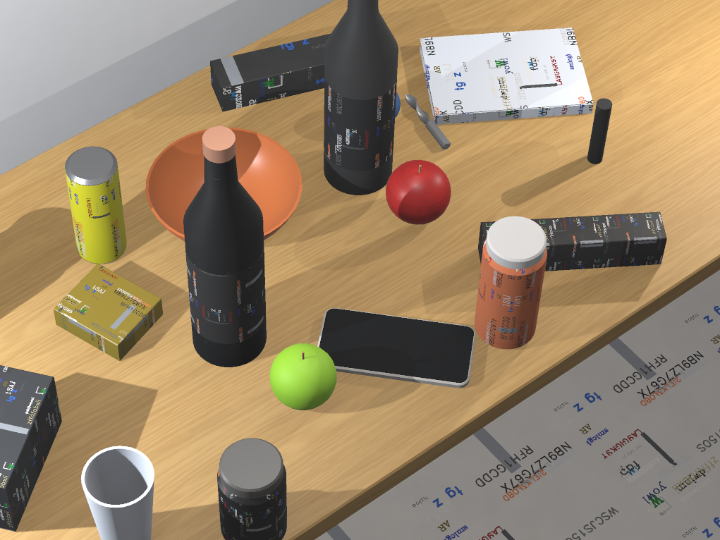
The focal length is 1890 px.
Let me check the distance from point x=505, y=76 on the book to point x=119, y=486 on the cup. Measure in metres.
0.7
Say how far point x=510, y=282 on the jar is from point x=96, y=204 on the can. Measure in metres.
0.43
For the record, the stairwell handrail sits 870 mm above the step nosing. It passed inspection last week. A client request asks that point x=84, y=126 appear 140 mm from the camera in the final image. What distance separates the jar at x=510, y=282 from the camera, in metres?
1.85
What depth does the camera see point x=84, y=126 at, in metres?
2.44
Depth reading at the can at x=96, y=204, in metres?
1.92
